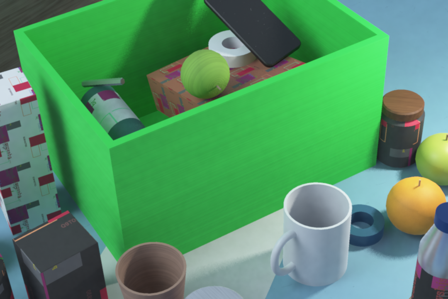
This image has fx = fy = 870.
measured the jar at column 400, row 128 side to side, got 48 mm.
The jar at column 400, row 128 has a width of 48 mm.
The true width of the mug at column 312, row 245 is 68 mm.
